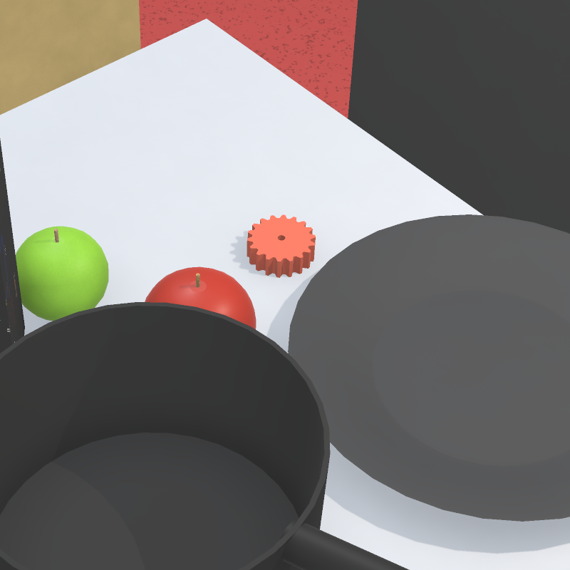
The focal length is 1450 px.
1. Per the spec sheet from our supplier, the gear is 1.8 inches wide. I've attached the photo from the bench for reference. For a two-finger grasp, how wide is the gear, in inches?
1.8 inches
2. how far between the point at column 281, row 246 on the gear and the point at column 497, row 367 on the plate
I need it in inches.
approximately 6.7 inches
